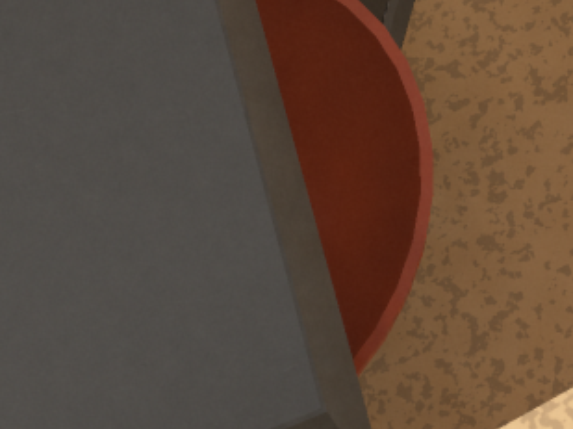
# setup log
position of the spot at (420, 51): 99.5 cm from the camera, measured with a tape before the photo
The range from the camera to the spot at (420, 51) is 99.5 cm.
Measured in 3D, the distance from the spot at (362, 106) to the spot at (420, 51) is 12.6 cm.
